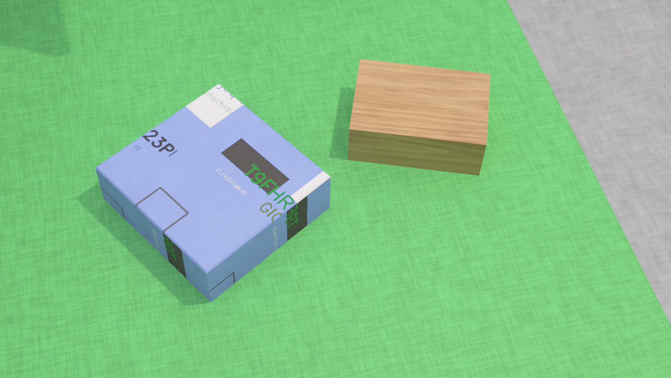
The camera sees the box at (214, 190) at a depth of 0.495 metres.
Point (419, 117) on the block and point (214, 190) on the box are 0.117 metres apart.
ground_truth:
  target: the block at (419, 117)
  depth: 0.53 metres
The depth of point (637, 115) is 1.567 metres.
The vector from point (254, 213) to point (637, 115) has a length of 1.203 metres.
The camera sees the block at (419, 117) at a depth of 0.53 metres.
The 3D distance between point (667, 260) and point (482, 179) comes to 0.959 metres.
